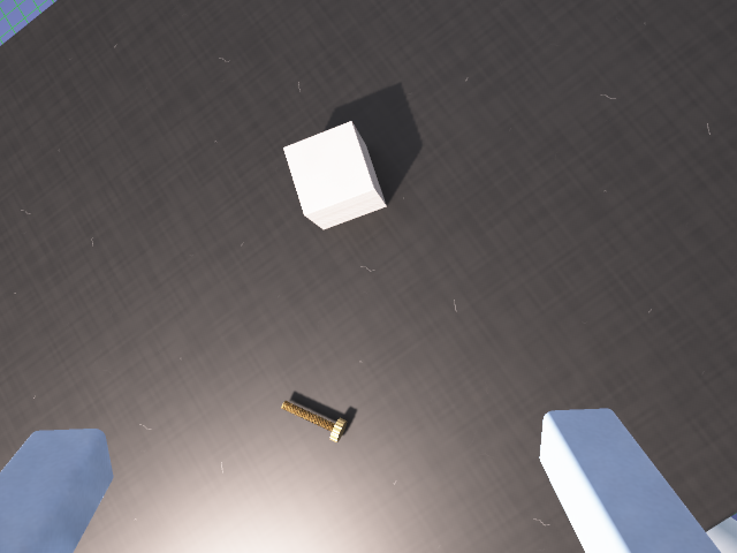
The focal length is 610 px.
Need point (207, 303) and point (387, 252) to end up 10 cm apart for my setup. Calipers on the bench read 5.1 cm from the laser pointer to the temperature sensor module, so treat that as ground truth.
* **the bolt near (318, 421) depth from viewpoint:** 37.6 cm.
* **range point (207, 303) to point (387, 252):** 12.6 cm.
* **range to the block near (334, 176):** 35.7 cm.
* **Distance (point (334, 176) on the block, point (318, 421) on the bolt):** 15 cm.
